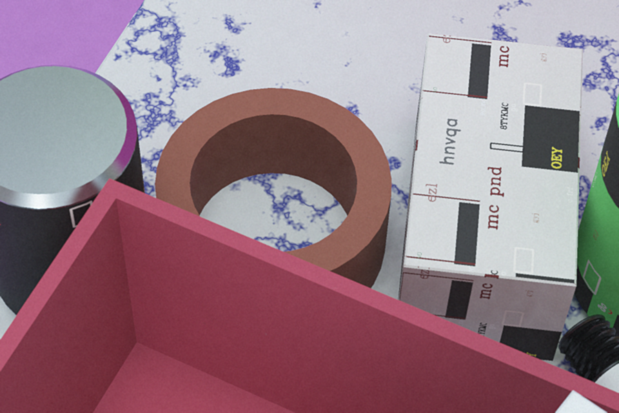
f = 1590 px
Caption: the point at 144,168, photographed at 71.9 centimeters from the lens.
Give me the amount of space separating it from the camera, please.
71.9 centimeters
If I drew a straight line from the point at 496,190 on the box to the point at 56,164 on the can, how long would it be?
17.6 centimeters
